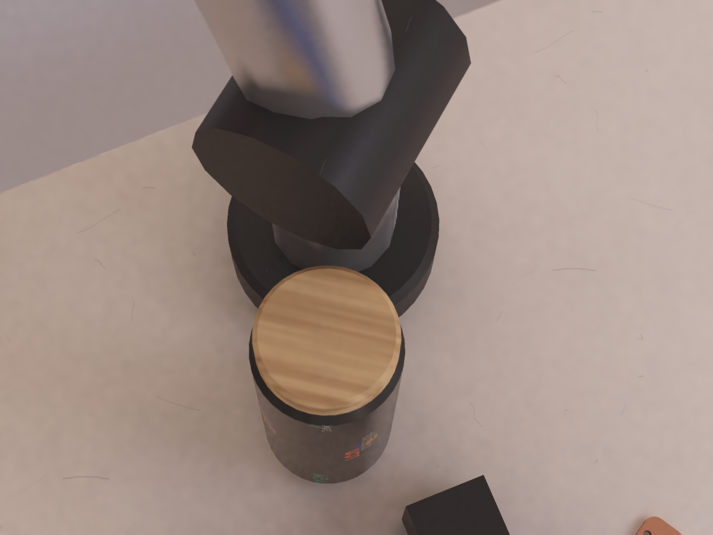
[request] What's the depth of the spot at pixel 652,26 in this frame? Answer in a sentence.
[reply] The camera is 69.1 cm from the spot at pixel 652,26.
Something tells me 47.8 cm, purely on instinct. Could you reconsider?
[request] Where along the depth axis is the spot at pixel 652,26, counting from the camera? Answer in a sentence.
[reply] I'd estimate 69.1 cm.
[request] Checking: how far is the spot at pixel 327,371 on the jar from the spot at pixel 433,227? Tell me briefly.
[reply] Close to 16.2 cm.
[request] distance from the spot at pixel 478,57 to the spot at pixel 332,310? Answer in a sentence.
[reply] That's roughly 25.5 cm.
